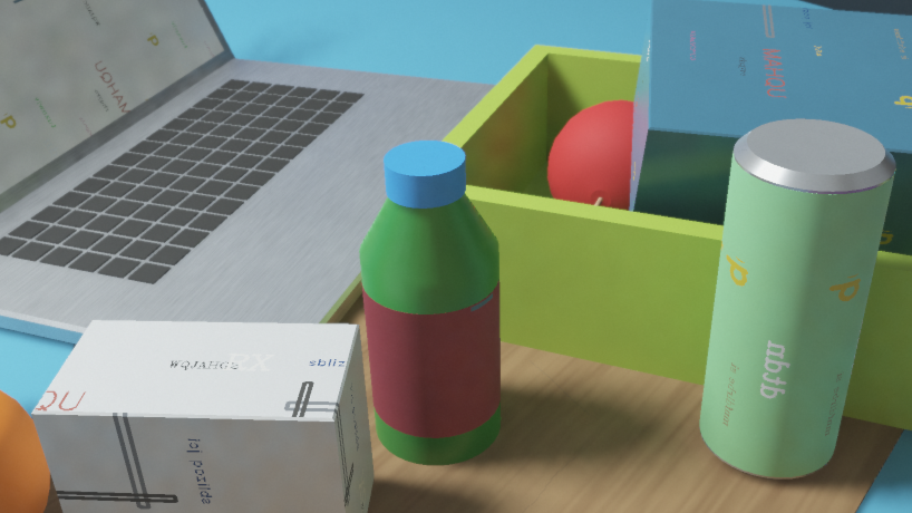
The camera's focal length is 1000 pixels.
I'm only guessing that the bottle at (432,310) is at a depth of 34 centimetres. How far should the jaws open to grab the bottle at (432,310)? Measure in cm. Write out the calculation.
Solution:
Distance ≈ 38.1 cm
Opposite edges: (363, 304), (498, 302)
Apparent span = √((498 − 363)² + (304 − 302)²) = 135 px
True span = distance × apparent span ÷ focal length = 38.1 × 135 ÷ 1000 = 5.1 cm
